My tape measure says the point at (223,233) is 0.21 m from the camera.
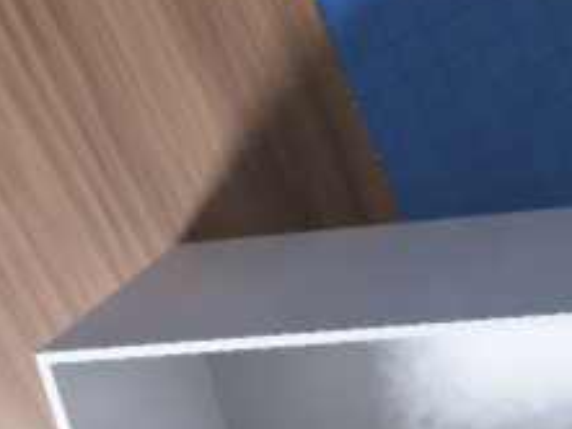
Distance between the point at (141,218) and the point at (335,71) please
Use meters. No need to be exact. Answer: 0.07
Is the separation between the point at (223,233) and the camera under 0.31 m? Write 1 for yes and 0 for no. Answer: 1
